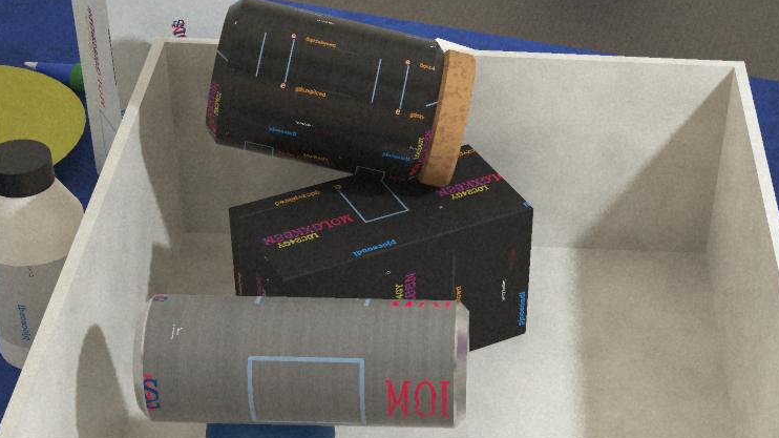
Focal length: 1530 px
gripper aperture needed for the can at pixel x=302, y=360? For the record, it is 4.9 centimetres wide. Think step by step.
Real size = 4.9 cm (your figure)
No estimate is needed, so the answer is 4.9 cm.
